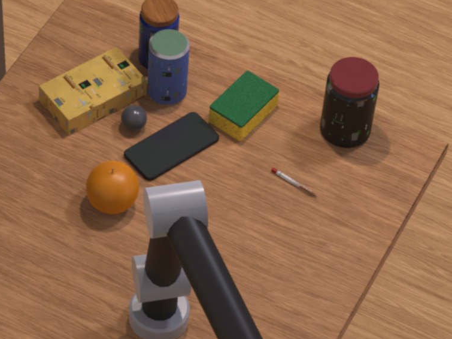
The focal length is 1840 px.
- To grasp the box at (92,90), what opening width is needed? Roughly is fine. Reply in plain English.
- I'd put it at 10 cm.
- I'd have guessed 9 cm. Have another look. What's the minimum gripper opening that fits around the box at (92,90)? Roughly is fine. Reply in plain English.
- I'd estimate 10 cm.
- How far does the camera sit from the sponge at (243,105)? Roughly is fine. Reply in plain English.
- Estimated at 300 cm.
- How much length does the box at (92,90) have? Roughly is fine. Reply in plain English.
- It measures roughly 16 cm.
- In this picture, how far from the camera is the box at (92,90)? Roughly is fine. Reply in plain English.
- I'd estimate 302 cm.
